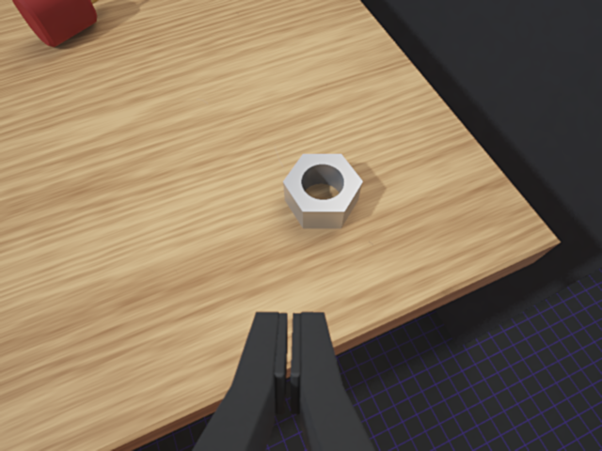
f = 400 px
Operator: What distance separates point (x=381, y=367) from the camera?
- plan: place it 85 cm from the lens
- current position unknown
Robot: About 73.2 cm.
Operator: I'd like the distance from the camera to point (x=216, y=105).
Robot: About 23 cm.
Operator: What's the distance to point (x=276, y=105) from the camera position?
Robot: About 23 cm.
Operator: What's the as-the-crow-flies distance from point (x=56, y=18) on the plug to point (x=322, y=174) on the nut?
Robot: About 19.1 cm.
